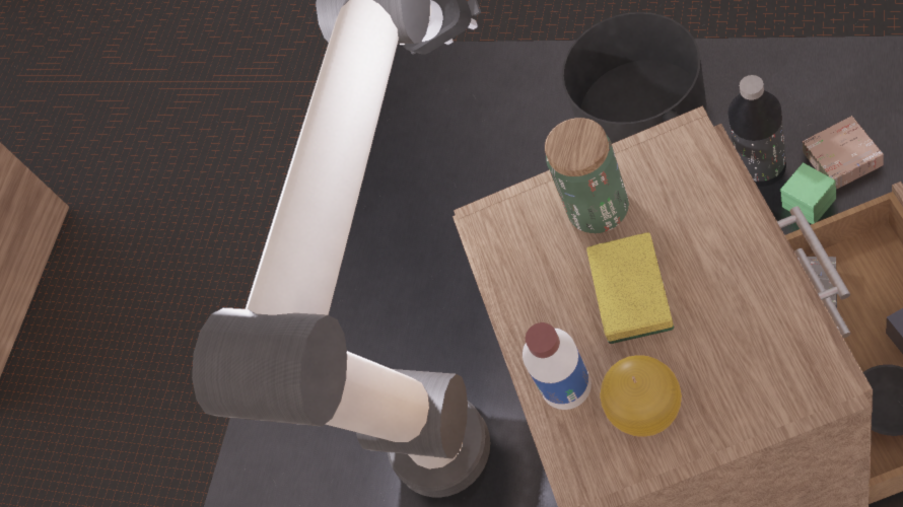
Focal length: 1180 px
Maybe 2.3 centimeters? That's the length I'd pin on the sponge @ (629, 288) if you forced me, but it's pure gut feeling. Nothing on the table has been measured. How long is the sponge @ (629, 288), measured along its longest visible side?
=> 10.6 centimeters
